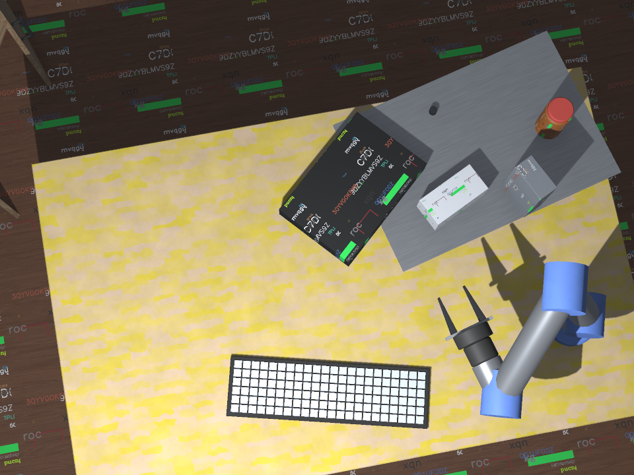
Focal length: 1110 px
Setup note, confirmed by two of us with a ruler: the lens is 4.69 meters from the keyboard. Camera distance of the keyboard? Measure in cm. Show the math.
Distance from the camera ≈ 469.0 cm (given)
There's nothing to calculate: the depth is 469.0 cm.
